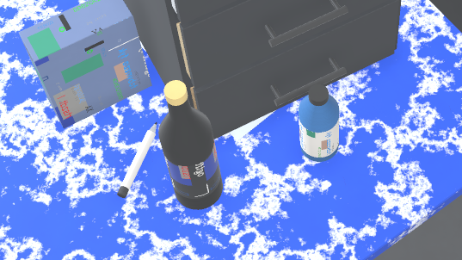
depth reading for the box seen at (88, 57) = 1.64 meters.
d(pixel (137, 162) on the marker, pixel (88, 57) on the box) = 0.19 meters.
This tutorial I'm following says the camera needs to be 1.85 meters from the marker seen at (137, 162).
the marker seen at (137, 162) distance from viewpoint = 1.7 meters.
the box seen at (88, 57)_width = 0.16 meters.
